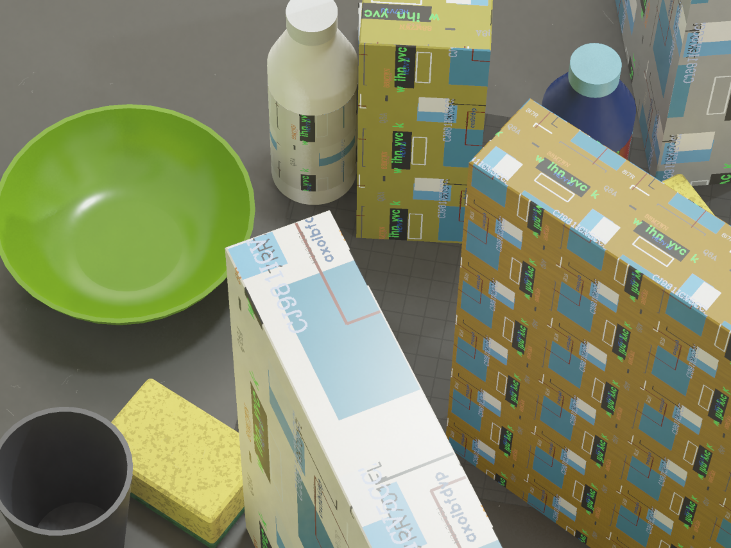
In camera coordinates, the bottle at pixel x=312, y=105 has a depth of 54.4 in.
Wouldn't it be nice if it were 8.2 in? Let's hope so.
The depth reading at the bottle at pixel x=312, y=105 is 54.4 in.
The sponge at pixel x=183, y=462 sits 52.5 in from the camera.
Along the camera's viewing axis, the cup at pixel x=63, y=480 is 52.6 in out.
